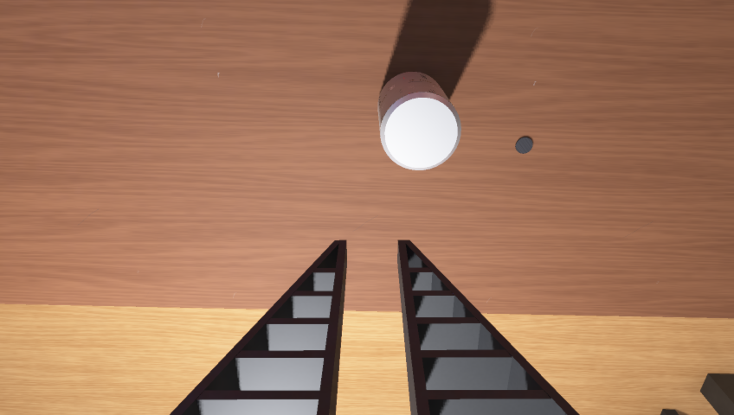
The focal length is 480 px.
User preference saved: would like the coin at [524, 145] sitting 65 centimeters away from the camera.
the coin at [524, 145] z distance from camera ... 55 centimeters
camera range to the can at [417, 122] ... 43 centimeters
